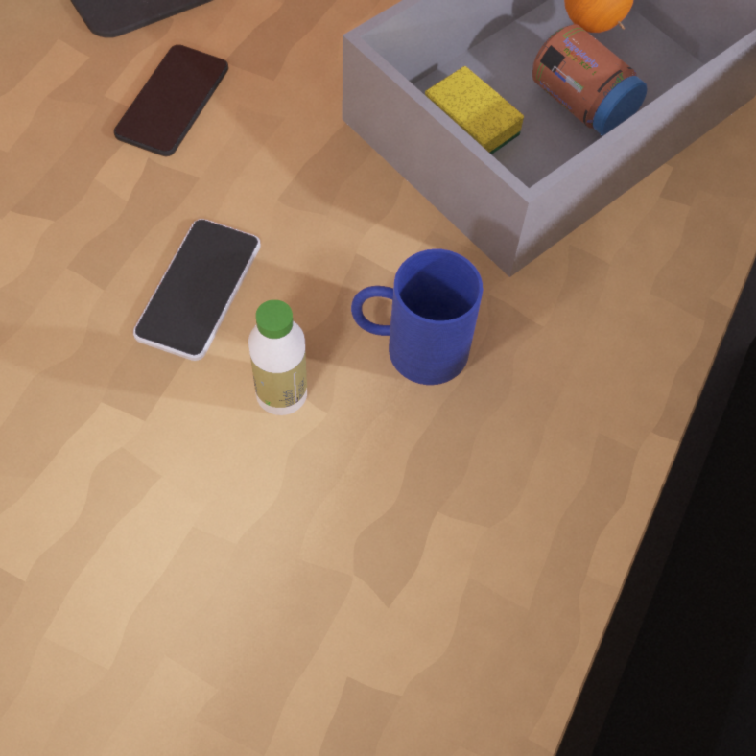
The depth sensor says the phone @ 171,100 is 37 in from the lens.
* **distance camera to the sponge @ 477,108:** 36 in
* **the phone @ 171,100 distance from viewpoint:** 37 in
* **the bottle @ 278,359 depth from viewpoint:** 29 in
